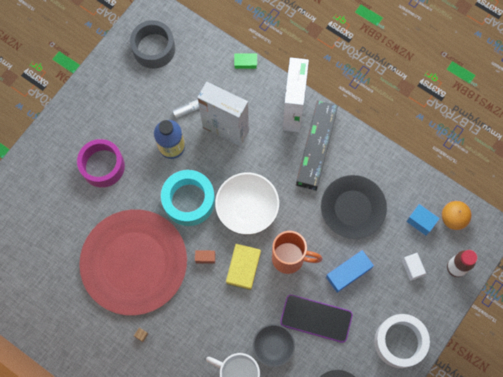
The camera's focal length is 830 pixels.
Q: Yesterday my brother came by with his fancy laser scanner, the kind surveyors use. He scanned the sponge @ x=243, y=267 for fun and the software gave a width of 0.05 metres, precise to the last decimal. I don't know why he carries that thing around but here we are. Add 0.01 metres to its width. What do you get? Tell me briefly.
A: That would be 0.06 metres.
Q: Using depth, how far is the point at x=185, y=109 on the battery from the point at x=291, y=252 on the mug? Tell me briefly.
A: I get 0.37 metres.
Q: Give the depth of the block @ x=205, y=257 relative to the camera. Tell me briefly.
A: The depth is 1.62 metres.
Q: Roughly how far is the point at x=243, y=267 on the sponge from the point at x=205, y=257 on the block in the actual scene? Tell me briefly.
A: Straight line: 0.08 metres.
